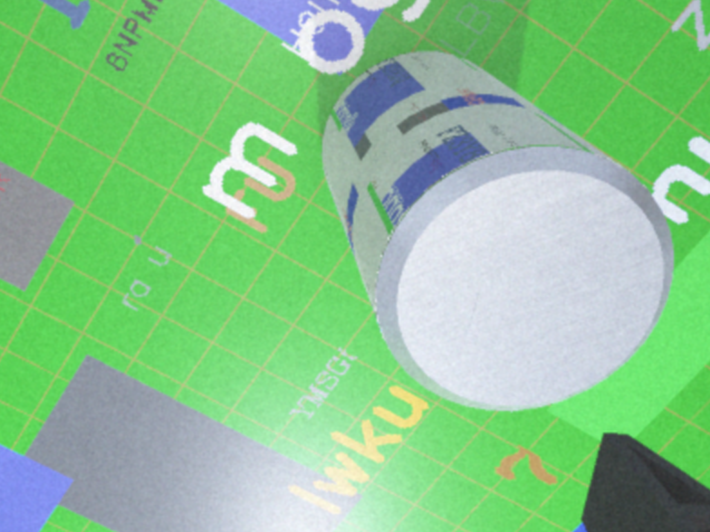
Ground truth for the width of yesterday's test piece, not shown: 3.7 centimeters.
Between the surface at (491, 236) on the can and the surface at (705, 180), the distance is 17 centimeters.
